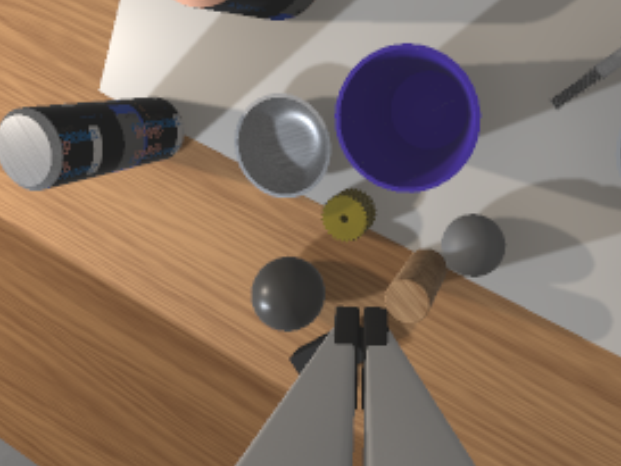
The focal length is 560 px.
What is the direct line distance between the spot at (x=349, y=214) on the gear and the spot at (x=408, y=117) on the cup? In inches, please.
3.2
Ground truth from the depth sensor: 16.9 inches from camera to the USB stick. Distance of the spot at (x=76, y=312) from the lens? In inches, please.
22.6
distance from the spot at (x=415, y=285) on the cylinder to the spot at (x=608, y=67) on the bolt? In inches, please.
7
